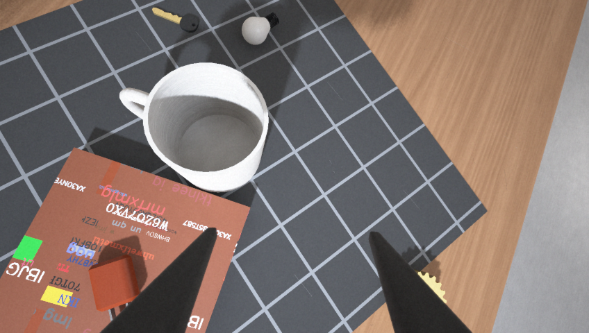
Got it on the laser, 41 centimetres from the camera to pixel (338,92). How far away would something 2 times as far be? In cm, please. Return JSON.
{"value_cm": 82}

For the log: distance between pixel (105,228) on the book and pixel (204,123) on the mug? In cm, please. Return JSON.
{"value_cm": 16.3}

